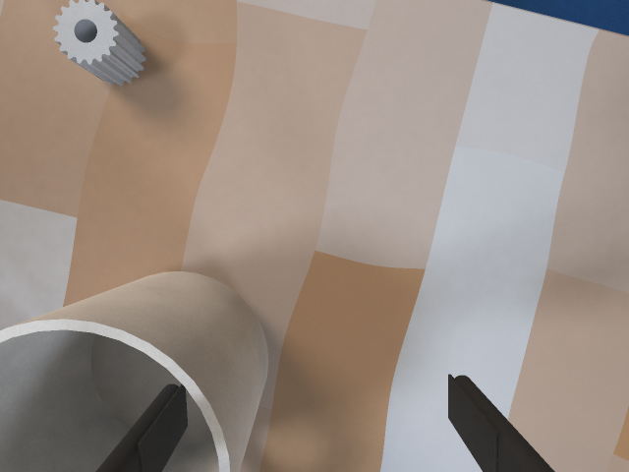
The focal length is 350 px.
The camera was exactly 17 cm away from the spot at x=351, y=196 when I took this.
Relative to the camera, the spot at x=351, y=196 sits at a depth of 17 cm.
